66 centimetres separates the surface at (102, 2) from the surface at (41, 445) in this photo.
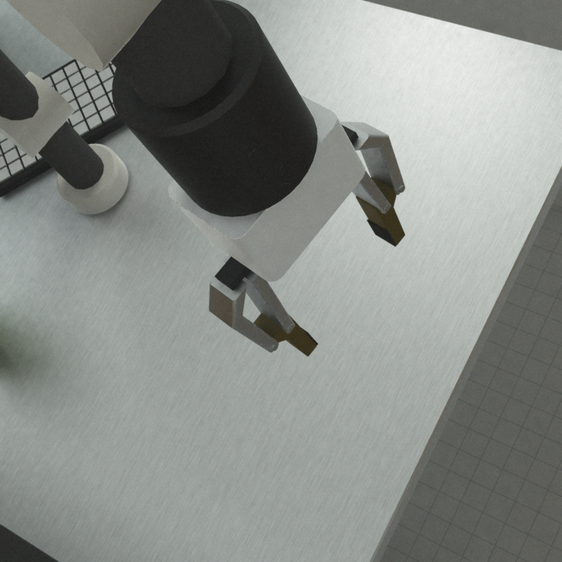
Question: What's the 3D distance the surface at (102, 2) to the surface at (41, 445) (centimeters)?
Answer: 66

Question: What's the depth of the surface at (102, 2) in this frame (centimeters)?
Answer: 27.3

